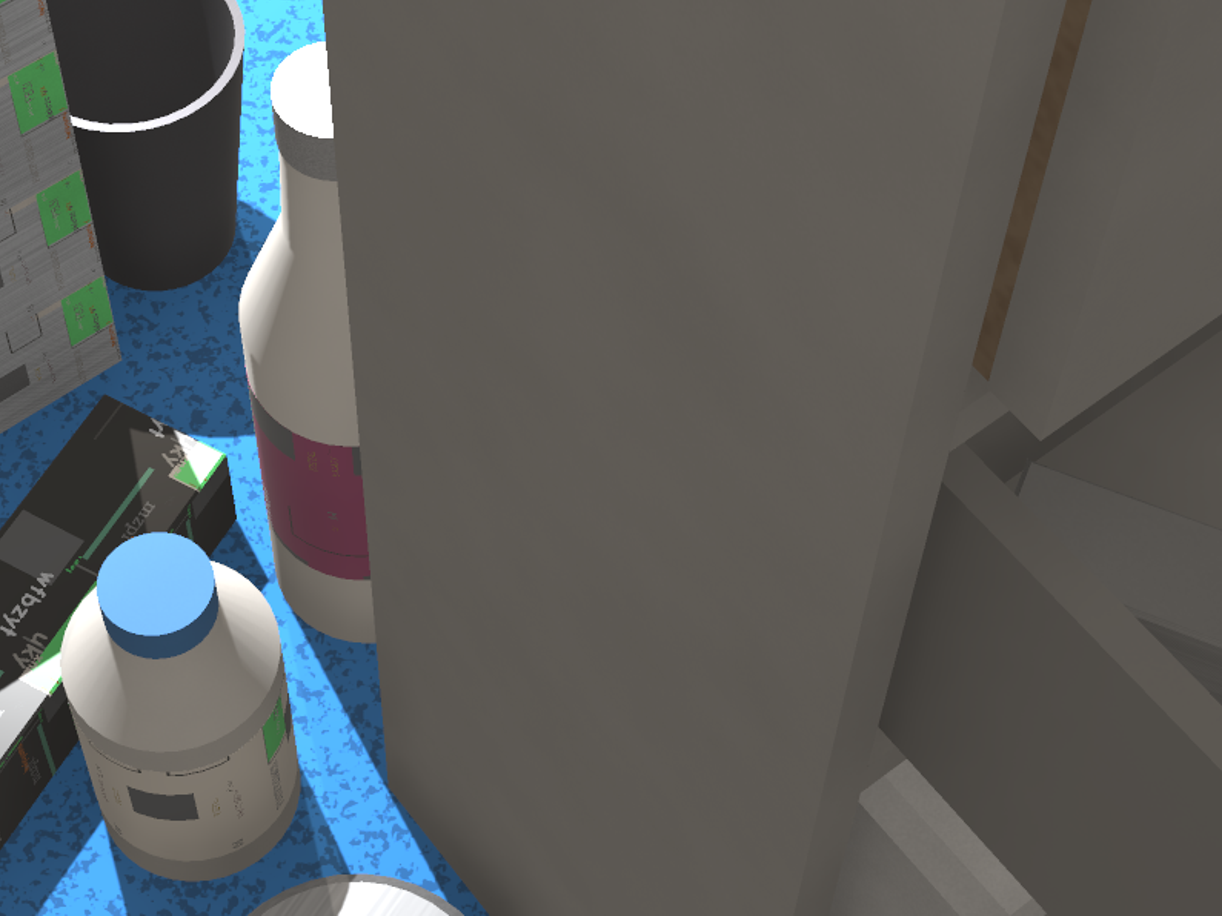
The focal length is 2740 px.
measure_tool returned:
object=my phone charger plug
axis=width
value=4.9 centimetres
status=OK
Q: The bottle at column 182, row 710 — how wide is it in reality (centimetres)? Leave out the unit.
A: 5.6
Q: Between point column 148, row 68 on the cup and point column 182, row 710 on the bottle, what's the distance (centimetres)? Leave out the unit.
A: 25.8
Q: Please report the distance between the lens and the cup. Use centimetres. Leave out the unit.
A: 88.9
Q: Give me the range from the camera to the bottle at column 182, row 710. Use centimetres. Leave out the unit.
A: 71.2
